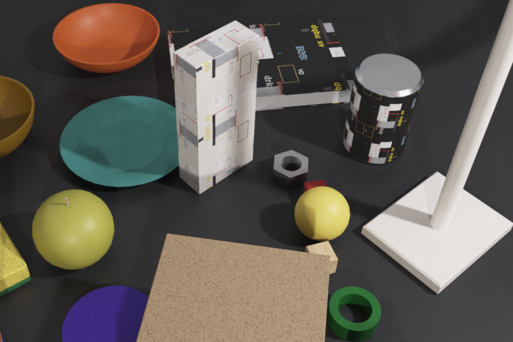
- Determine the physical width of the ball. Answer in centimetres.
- It measures about 5.5 cm.
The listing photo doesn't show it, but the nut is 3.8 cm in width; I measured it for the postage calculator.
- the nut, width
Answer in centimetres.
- It's 3.8 cm.
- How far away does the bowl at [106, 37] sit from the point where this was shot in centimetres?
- Depth: 96.4 cm.
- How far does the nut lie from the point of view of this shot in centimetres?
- 78.3 cm from the camera.
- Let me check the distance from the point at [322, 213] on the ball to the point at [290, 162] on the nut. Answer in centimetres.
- It comes to 12.1 cm.
